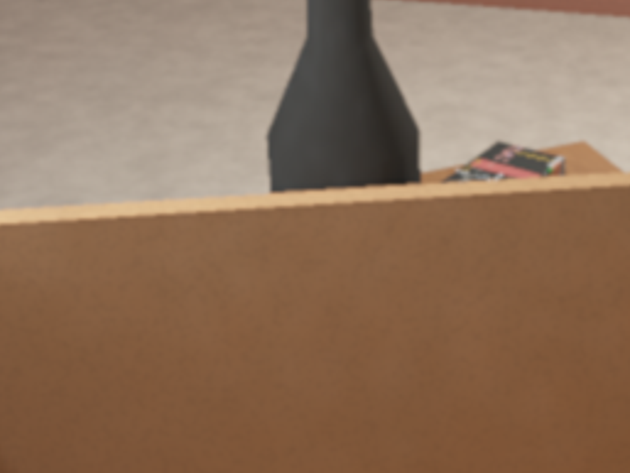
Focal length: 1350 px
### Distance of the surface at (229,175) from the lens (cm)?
245.2 cm or so.

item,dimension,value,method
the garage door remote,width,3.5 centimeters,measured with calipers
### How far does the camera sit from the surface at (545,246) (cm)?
Roughly 54.6 cm from the viewpoint.

